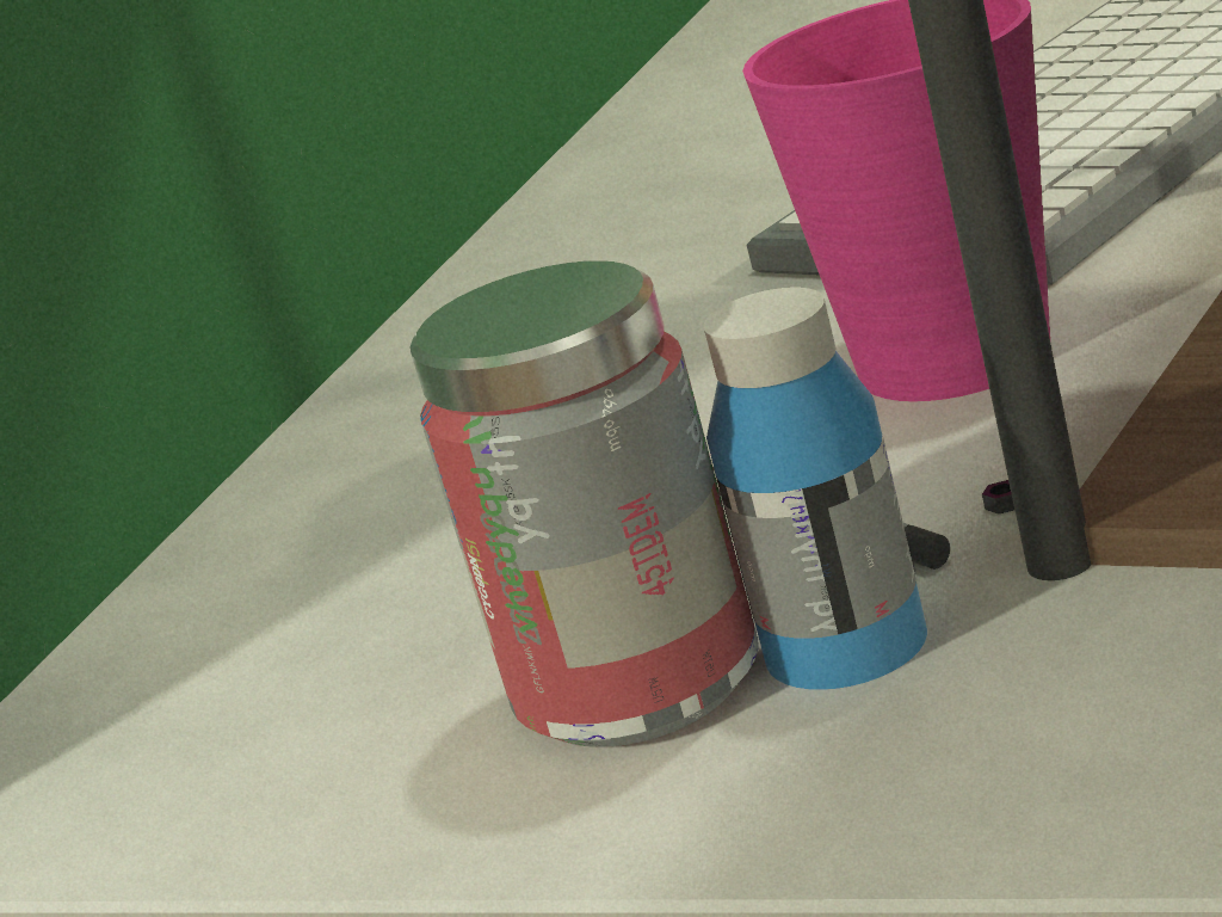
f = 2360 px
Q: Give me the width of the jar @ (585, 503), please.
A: The true width of the jar @ (585, 503) is 6.5 cm.
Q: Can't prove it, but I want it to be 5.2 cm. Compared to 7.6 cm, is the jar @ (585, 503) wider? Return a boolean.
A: false
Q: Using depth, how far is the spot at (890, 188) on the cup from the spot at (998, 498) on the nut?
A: Between the spot at (890, 188) on the cup and the spot at (998, 498) on the nut, the distance is 10.4 cm.
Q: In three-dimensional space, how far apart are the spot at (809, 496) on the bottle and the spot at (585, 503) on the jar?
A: The direct distance between the spot at (809, 496) on the bottle and the spot at (585, 503) on the jar works out to 5.5 cm.
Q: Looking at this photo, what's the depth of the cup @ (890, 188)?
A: Along the camera's viewing axis, the cup @ (890, 188) is 69.5 cm out.
